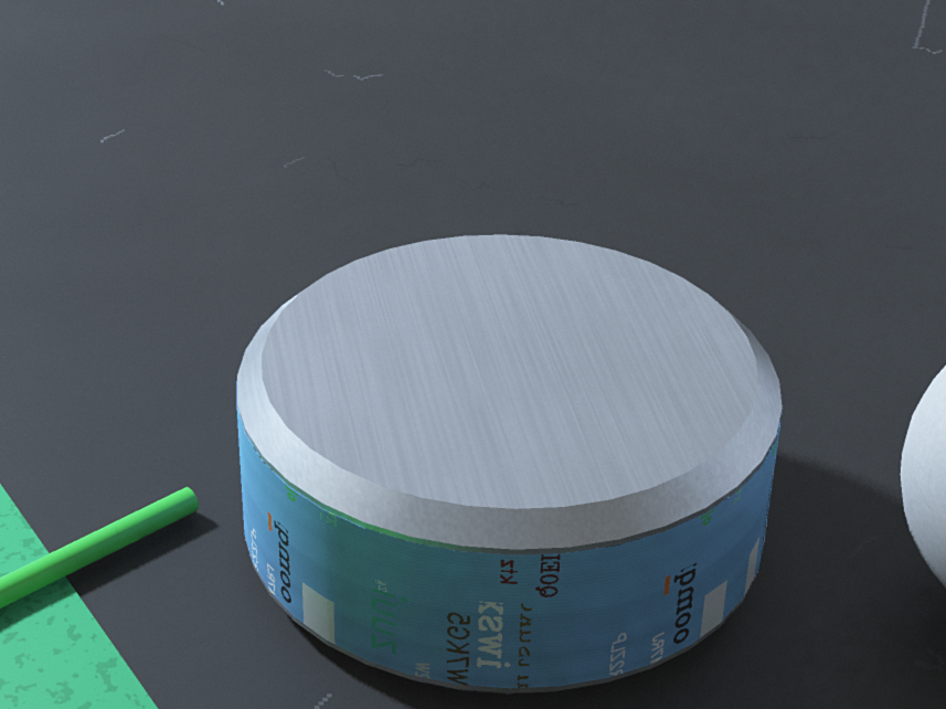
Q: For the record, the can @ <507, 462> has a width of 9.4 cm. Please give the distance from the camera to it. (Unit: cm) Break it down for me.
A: True size = 9.4 cm (given)
Opposite edges: (241, 463), (774, 463)
Apparent size = 774 - 241 = 533 px
Focal length ~ 1890 px
Distance = focal length * true size / apparent size = 1890 * 9.4 / 533 = 33.3 cm
